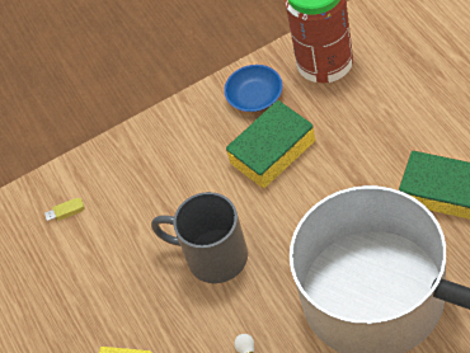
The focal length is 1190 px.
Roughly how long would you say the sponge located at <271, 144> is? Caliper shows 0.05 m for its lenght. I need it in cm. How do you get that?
Actual span ≈ 5.0 cm (as stated)
There's nothing to calculate: the length is 5.0 cm.
